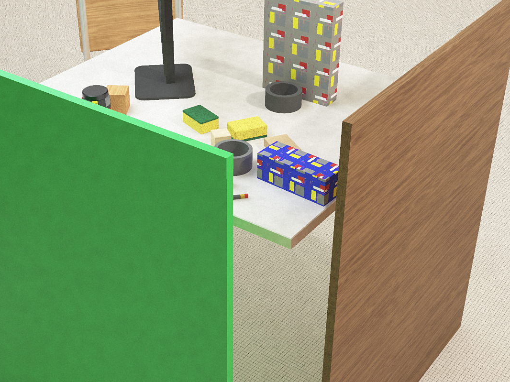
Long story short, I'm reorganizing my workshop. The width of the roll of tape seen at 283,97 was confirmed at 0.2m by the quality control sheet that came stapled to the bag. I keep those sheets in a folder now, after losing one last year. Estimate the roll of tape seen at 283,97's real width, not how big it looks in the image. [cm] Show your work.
Physical size = 20.0 cm (as stated)
No estimate is needed, so the answer is 20.0 cm.
